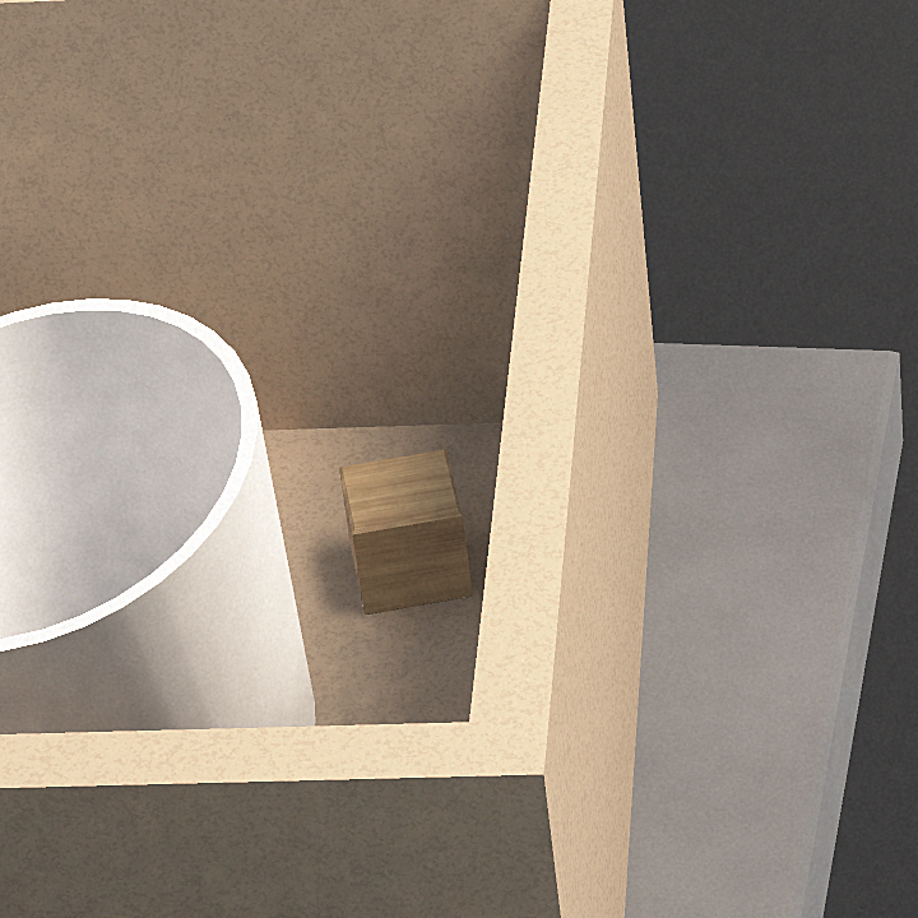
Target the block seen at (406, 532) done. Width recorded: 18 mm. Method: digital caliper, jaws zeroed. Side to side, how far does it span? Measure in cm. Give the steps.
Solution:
True size ≈ 1.8 cm (from the question)
So the width is 1.8 cm.
